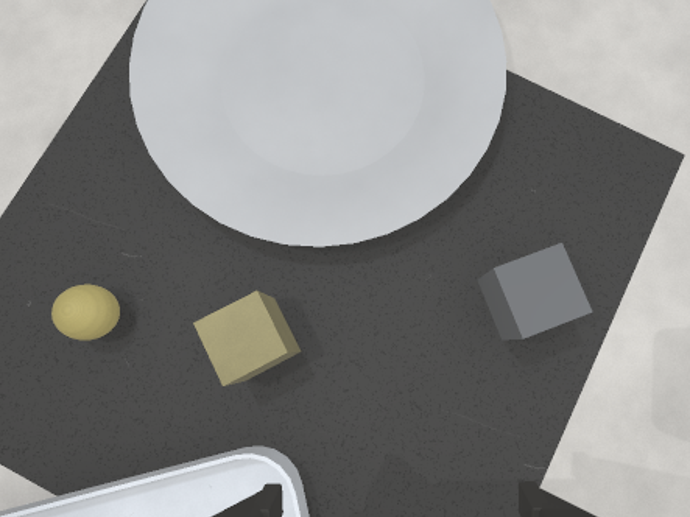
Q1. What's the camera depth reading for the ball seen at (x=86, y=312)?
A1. 0.232 meters

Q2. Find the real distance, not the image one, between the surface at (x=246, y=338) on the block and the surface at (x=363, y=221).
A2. 0.087 meters

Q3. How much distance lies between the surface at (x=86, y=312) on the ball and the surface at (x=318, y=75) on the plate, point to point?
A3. 0.186 meters

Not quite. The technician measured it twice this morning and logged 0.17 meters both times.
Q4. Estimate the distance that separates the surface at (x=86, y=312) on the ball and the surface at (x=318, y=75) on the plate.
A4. 0.17 meters

